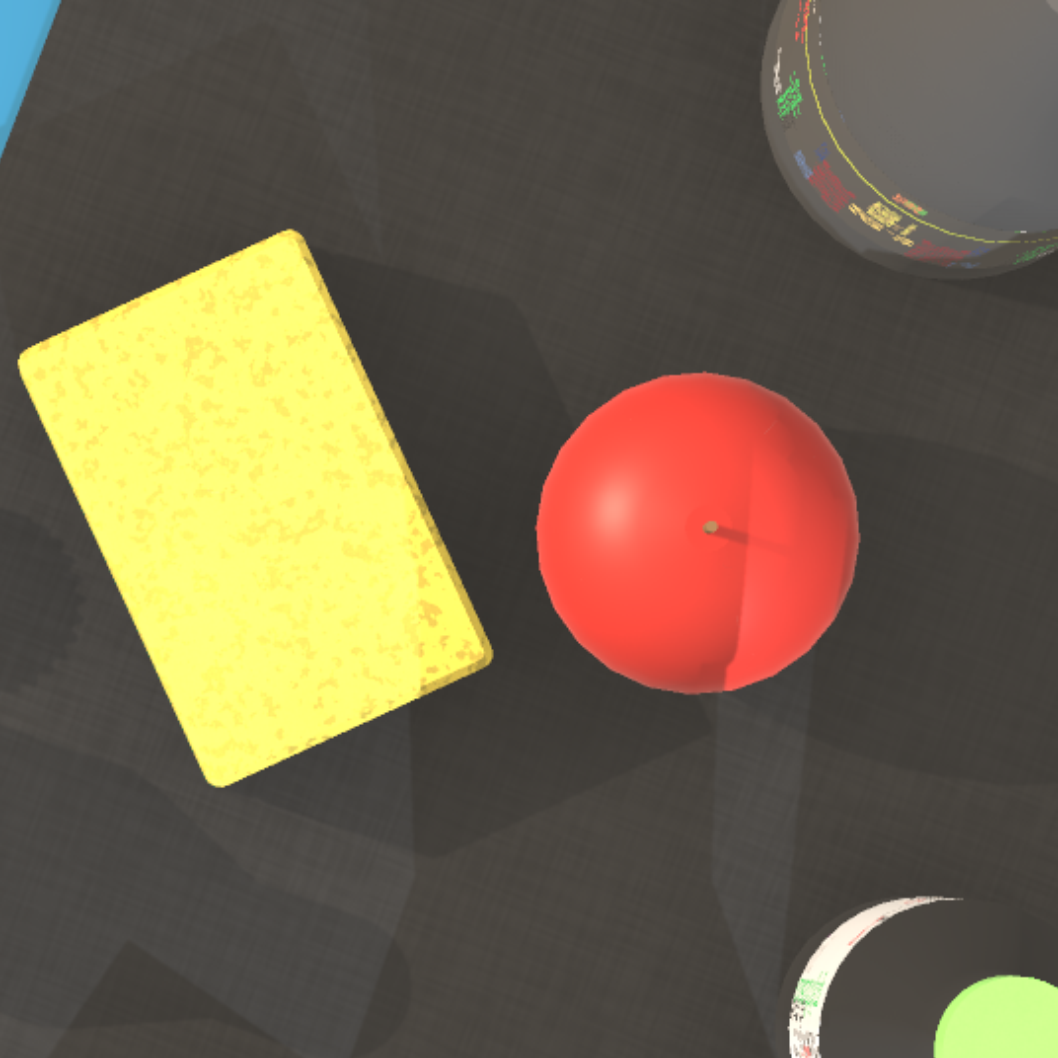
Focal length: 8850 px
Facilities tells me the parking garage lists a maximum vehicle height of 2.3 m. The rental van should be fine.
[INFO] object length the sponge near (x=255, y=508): 0.1 m
